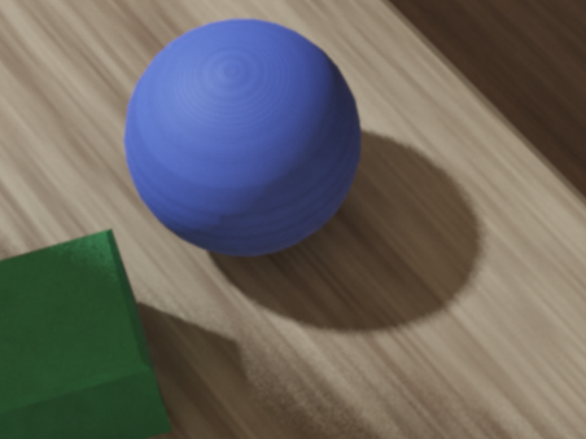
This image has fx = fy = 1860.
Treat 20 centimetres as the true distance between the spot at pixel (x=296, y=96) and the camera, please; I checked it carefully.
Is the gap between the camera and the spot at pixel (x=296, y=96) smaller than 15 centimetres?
No

